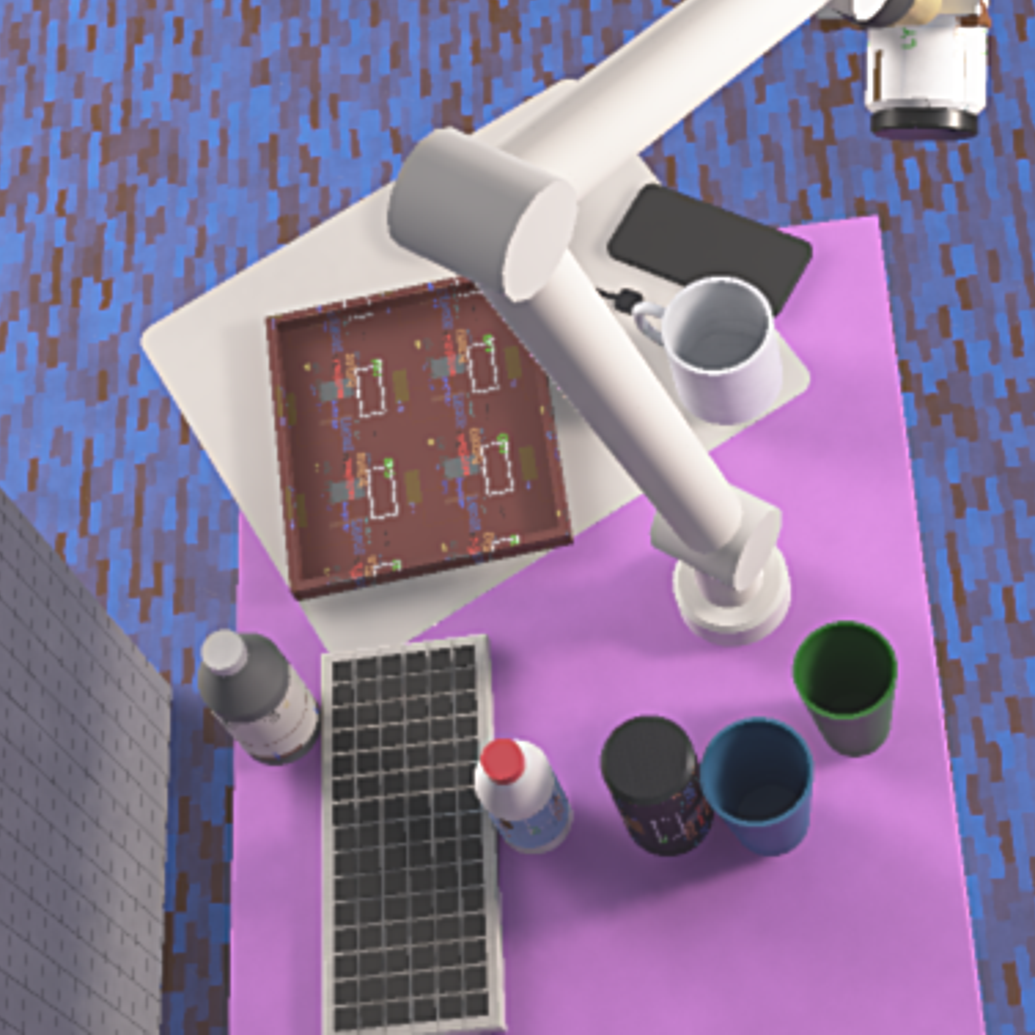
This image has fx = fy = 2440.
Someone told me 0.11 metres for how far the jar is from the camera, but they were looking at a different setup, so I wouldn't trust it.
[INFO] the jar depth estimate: 1.66 metres
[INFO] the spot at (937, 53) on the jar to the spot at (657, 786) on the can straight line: 0.54 metres
